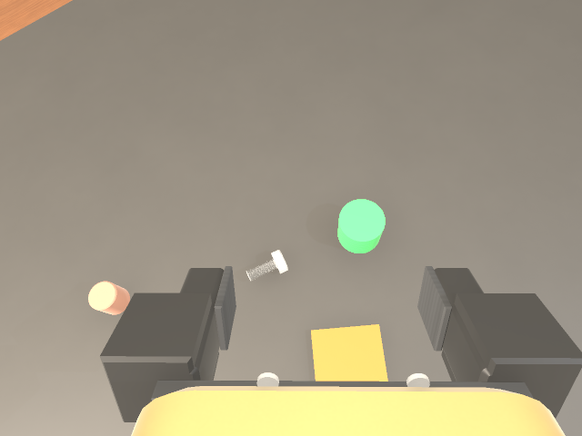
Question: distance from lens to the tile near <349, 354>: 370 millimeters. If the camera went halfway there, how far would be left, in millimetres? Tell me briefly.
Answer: It works out to 185 millimeters.

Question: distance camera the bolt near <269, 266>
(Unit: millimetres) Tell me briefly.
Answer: Along the camera's viewing axis, the bolt near <269, 266> is 399 millimeters out.

